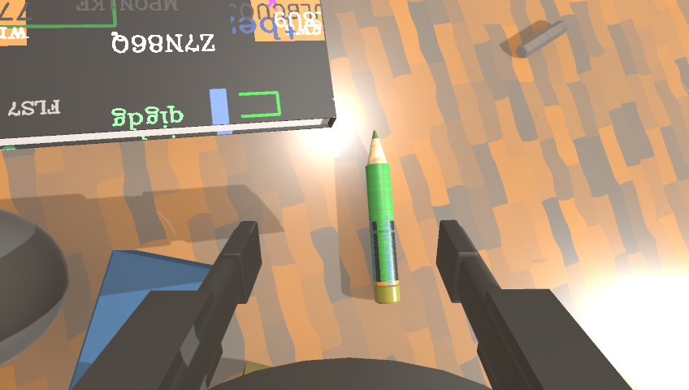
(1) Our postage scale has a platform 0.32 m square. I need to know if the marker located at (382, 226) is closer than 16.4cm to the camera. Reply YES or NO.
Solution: NO.
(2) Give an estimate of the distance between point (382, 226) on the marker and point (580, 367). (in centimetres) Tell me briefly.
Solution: The 3D distance between point (382, 226) on the marker and point (580, 367) comes to 12.3cm.
